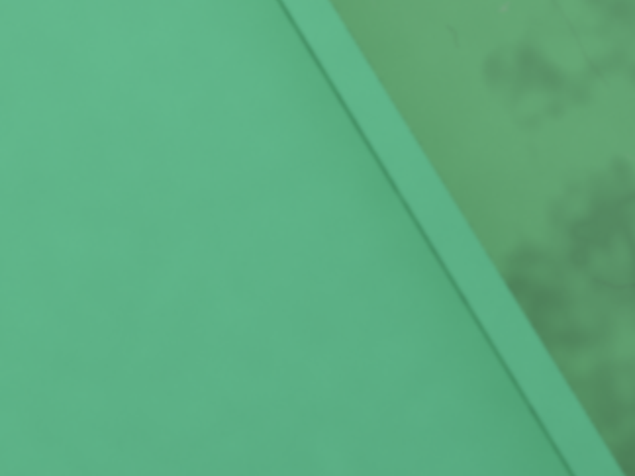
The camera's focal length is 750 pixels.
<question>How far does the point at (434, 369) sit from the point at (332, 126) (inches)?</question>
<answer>1.9 in</answer>
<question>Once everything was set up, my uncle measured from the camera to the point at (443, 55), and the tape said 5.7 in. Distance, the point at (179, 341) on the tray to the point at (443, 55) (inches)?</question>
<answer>2.9 in</answer>
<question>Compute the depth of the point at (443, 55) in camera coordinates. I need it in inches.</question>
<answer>5.7 in</answer>
